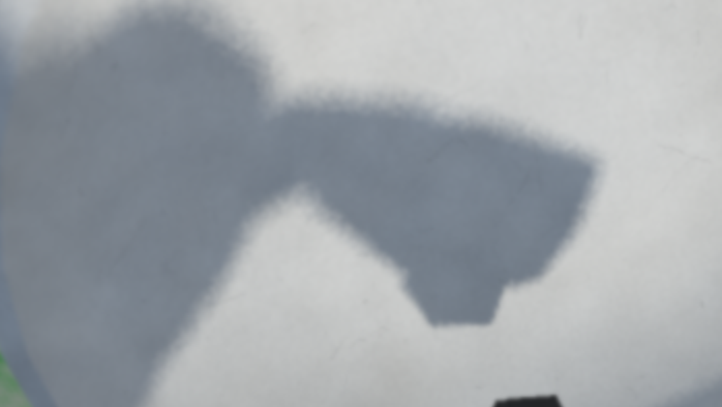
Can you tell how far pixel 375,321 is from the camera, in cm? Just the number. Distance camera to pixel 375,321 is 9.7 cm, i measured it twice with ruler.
9.7
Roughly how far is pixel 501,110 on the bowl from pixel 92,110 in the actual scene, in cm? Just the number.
4.9
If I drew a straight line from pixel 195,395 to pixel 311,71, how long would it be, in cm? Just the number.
4.2
